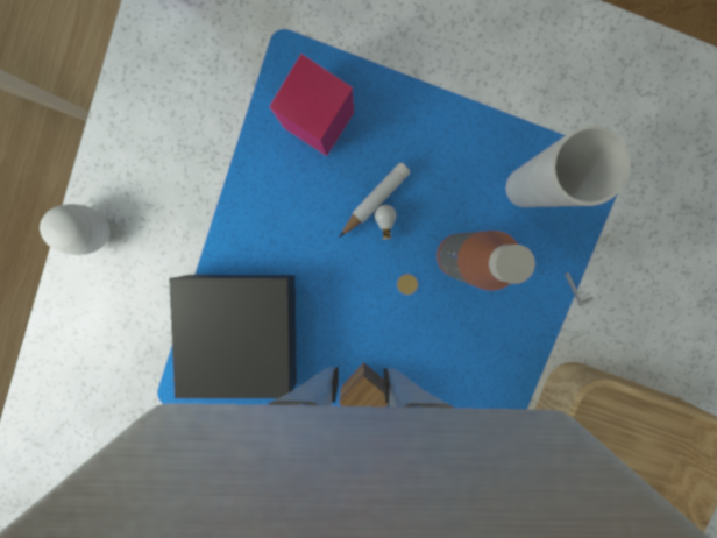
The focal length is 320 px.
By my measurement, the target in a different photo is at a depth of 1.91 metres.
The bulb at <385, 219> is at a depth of 0.35 metres.
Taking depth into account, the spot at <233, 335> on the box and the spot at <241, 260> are 0.09 metres apart.
